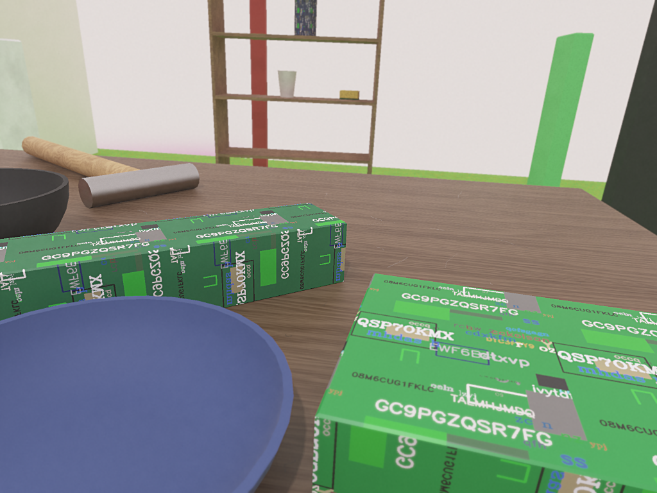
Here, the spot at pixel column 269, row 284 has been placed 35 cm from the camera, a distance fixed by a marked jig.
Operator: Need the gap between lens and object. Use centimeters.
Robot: 35
